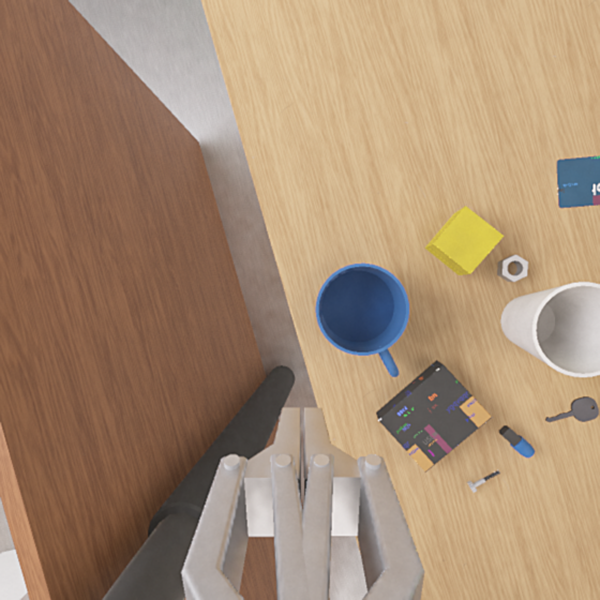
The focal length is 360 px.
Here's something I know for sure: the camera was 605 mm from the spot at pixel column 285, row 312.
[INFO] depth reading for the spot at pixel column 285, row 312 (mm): 605
